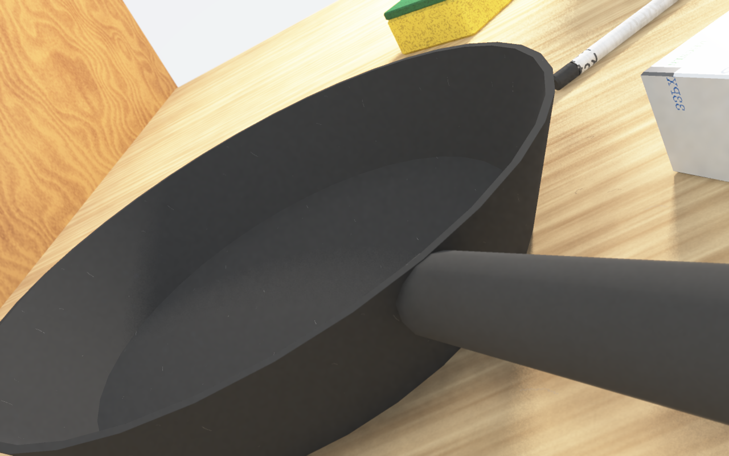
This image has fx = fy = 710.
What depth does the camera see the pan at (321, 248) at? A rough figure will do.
Approx. 0.31m
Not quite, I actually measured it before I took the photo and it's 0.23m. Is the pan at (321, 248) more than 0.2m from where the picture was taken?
Yep
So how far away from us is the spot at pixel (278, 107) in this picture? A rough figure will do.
Approx. 0.46m
